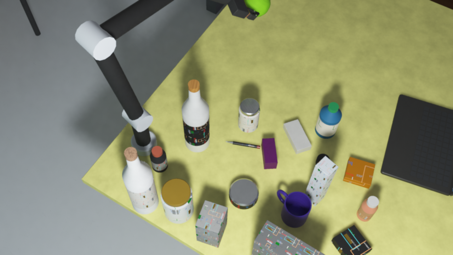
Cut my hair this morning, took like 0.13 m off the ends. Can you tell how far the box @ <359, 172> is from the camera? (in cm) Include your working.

Real size ≈ 8.0 cm
Endpoints: (345, 168), (372, 176)
Size in pixels = √((372 - 345)² + (176 - 168)²) = 28 px
Focal length ≈ 500 px
Distance = focal length · real size / size in pixels = 500 · 8.0 / 28 = 142.9 cm
